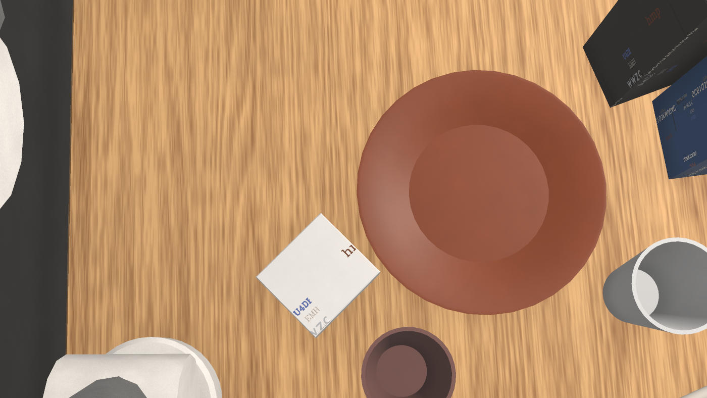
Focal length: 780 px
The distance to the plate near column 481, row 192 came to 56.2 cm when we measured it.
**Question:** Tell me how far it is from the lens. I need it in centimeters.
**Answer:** 56.2 cm.

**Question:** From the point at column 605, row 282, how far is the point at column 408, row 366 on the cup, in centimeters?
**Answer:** I get 15 cm.

